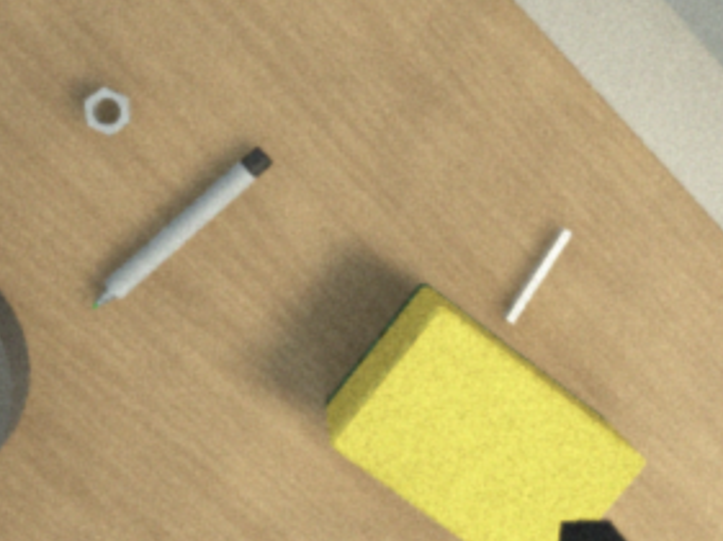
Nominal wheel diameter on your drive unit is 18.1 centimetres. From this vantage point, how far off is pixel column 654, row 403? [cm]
37.8 centimetres
